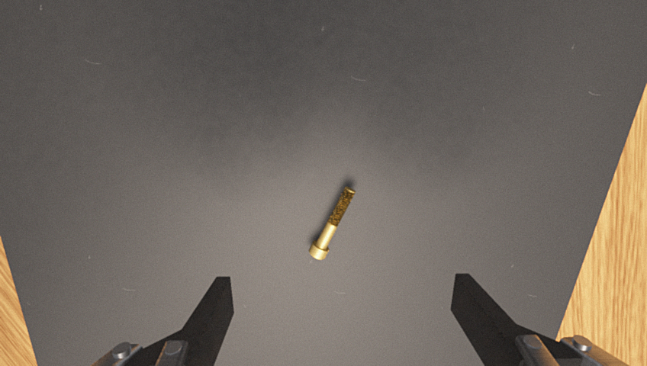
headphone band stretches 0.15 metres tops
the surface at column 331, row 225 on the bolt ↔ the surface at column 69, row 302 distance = 0.196 metres.
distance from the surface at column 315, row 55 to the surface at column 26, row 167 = 0.19 metres.
